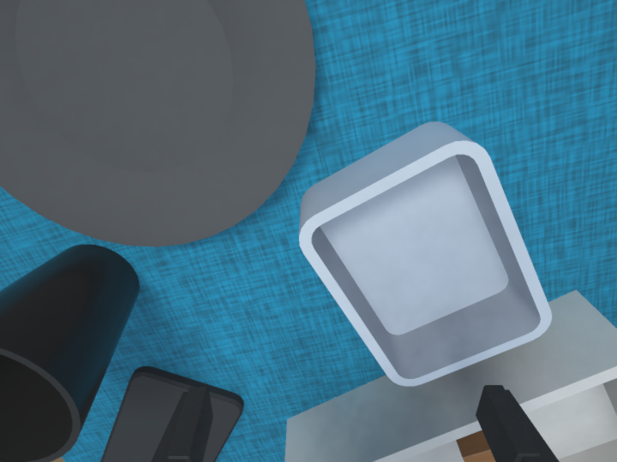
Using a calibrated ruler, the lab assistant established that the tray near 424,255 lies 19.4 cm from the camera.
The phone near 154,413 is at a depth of 23.7 cm.
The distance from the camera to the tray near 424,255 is 19.4 cm.
